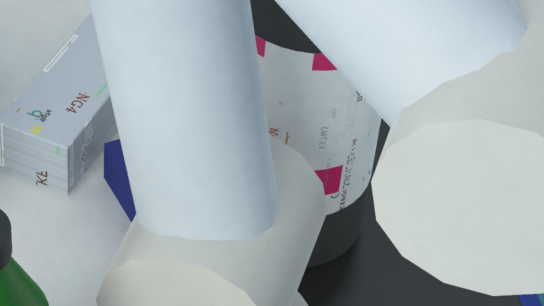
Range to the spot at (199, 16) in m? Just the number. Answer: 0.603
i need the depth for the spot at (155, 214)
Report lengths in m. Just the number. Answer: 0.675
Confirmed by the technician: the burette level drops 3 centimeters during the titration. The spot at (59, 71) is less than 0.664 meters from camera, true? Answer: no
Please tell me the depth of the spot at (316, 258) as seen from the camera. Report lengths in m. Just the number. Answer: 0.847
